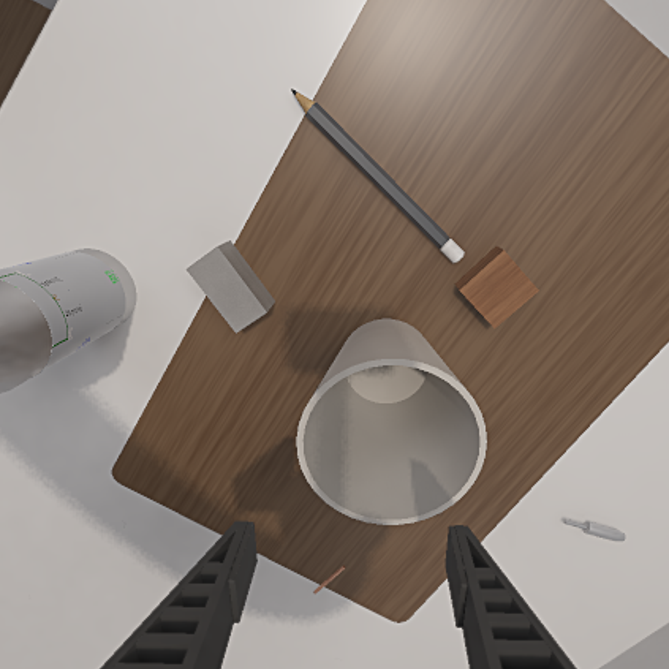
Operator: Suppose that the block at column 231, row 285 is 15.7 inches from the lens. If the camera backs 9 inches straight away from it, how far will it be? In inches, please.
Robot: Going by the figure you gave, it's 24.7 inches.
